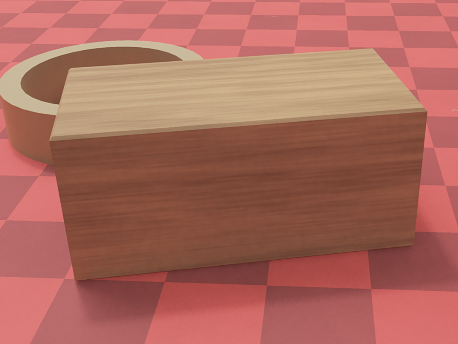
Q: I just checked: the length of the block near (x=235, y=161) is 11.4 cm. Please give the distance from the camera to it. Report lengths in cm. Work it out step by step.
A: Physical span ≈ 11.4 cm (given)
Edge pixels: (56, 176), (424, 137)
Span in the image = √((424 − 56)² + (176 − 137)²) = 370 px
Focal length ≈ 690 px
Distance from the camera = focal length × physical span ÷ span in the image = 690 × 11.4 ÷ 370 = 21.3 cm
